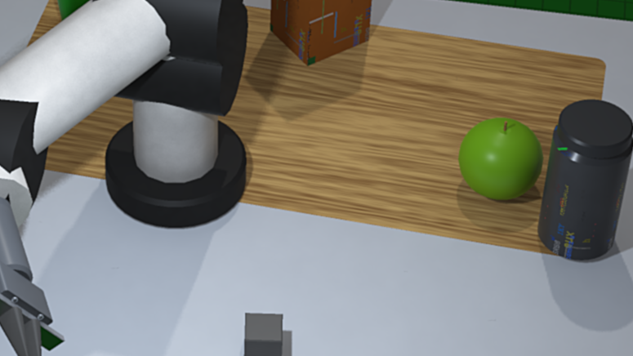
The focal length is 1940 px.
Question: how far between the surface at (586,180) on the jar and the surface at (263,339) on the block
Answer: 32 cm.

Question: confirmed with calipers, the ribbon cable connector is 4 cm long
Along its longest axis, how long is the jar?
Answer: 15 cm.

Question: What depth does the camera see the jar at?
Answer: 170 cm.

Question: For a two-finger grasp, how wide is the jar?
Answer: 7 cm.

